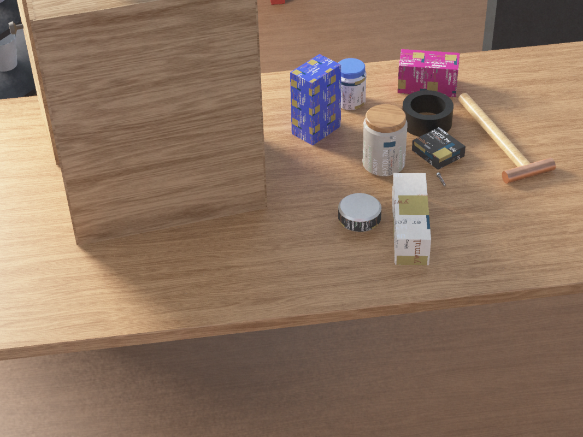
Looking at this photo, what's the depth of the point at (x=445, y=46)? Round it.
4.2m.
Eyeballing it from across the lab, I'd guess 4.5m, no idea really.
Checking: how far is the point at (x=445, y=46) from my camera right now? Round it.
4.2m.
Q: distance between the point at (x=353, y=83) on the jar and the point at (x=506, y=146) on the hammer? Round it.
0.4m.
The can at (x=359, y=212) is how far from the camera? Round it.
2.2m.
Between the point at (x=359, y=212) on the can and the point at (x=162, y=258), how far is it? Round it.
0.4m.
